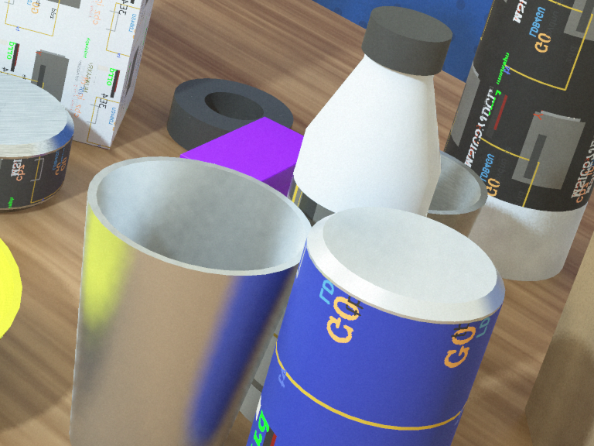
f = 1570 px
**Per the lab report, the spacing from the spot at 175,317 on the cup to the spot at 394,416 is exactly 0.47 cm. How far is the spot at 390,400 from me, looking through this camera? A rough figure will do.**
Approximately 49 cm

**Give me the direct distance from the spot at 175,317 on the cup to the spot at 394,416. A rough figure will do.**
It looks closer to 8 cm, so I'd double-check that 0.47 cm.

